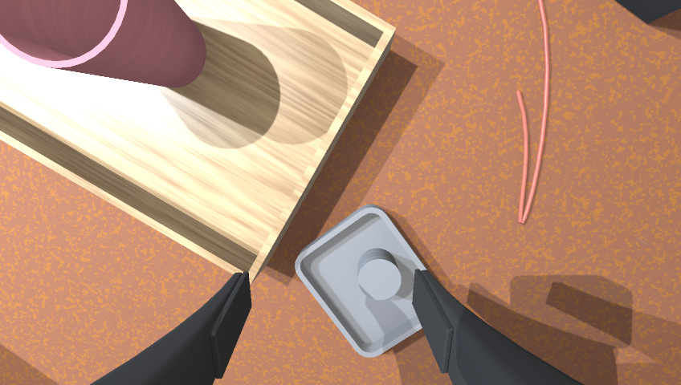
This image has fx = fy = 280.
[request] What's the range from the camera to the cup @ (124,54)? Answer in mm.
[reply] 140 mm.
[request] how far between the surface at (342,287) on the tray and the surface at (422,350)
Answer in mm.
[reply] approx 84 mm
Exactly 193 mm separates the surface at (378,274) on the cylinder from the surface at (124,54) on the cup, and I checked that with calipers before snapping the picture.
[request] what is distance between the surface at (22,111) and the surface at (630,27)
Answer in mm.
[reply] 455 mm
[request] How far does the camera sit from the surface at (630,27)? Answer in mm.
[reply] It's 194 mm away.
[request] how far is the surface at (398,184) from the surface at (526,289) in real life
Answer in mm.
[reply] It comes to 130 mm.
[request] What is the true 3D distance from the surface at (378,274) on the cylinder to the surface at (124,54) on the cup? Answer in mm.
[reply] You said it's 193 mm.
